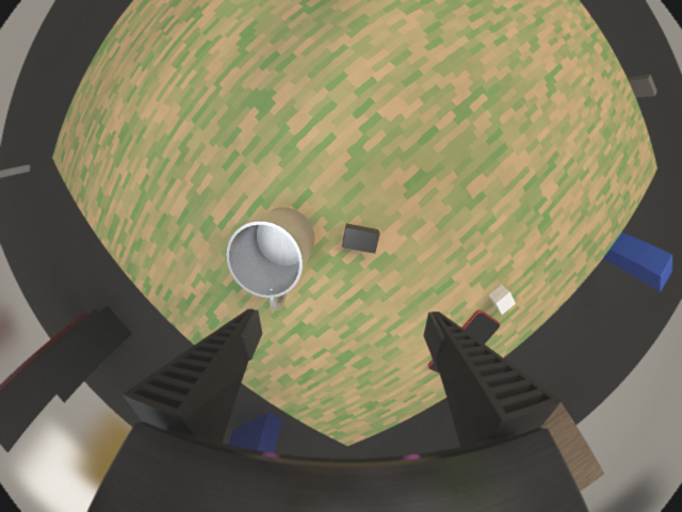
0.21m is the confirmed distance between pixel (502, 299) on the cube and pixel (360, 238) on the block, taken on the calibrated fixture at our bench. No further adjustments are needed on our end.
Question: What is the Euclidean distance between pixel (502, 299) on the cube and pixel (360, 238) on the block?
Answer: 0.21m

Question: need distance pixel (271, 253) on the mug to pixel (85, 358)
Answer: 1.69m

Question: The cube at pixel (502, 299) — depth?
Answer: 0.29m

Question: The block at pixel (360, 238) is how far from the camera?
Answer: 0.28m

